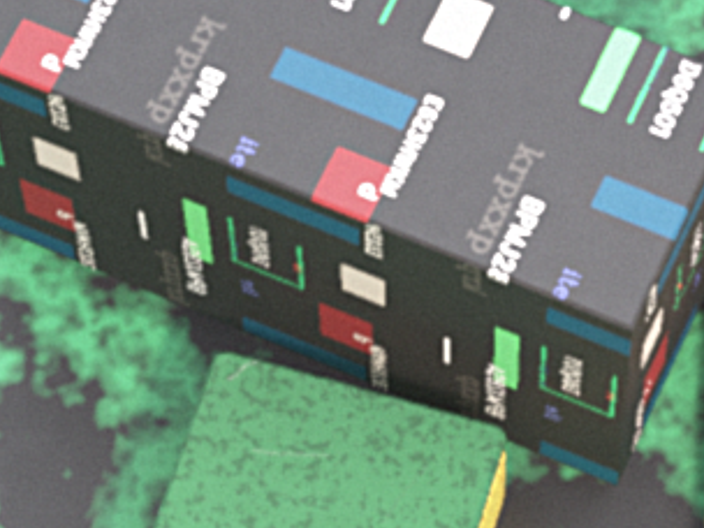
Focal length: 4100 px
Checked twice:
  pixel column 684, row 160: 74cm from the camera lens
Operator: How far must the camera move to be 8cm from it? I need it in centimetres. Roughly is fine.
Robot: 66cm
